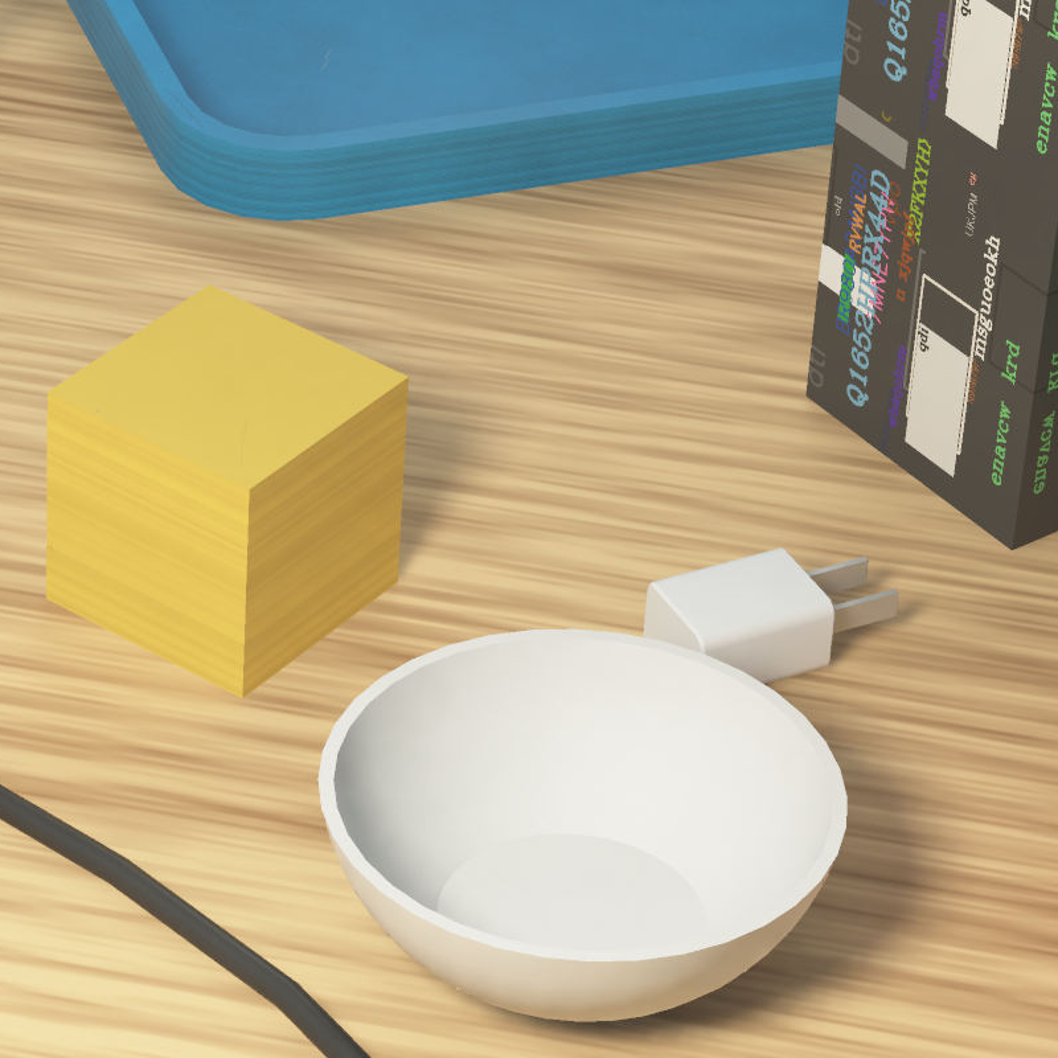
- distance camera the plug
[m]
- ~1.094m
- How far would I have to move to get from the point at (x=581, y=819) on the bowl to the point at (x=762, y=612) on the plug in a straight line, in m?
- ~0.069m
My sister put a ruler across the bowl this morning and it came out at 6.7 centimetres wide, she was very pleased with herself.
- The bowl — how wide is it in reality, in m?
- 0.067m
